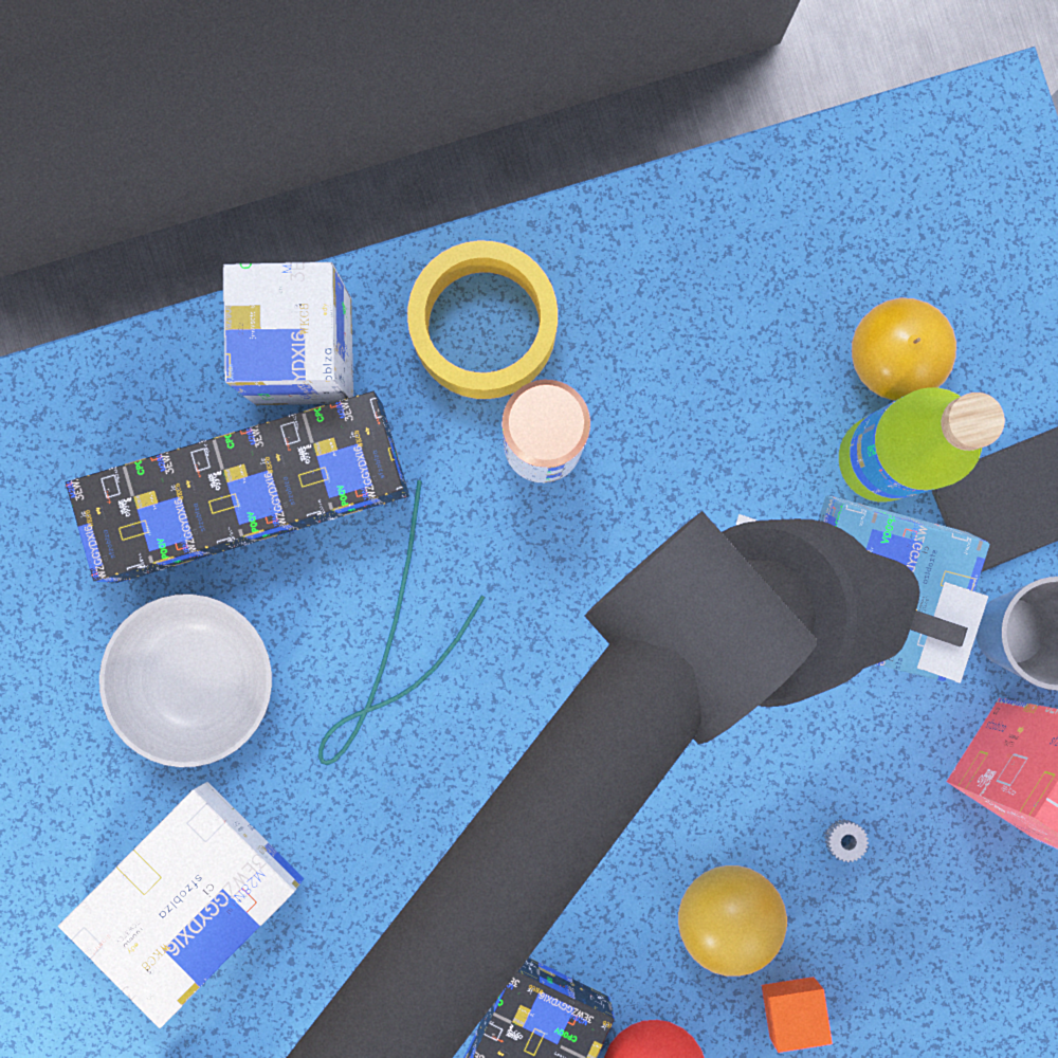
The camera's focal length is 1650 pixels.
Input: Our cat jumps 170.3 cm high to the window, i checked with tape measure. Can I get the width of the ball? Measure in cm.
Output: For the ball, the width is 6.9 cm.
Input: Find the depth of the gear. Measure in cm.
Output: Along the camera's viewing axis, the gear is 109.5 cm out.
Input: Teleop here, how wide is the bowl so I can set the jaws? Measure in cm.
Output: In reality, the bowl is 11.1 cm wide.
